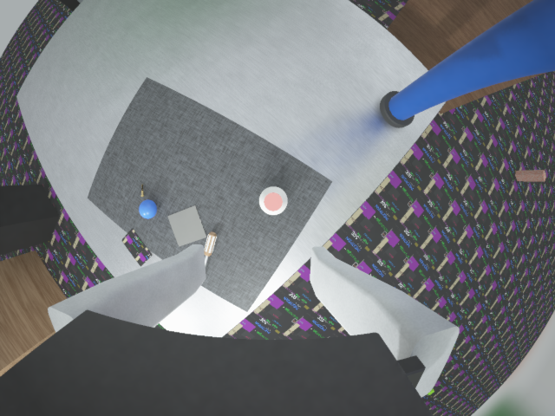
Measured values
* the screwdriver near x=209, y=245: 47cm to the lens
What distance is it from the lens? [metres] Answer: 0.47 m
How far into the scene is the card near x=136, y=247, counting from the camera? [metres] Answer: about 0.488 m
